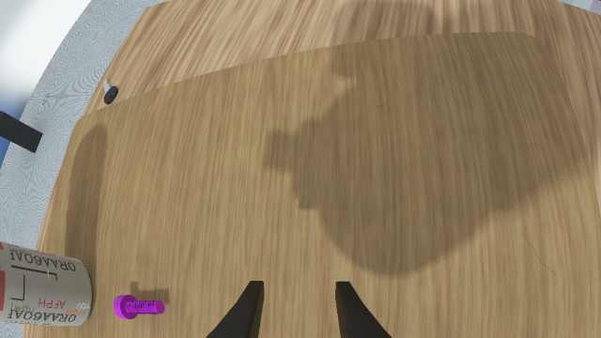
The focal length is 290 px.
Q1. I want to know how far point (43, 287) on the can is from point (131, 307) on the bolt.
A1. Close to 2.6 inches.

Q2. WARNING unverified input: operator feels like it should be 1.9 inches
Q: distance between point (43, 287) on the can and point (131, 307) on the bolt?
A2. They're about 2.6 inches apart.

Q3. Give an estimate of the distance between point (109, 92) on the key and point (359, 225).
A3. Around 10.2 inches, point to point.

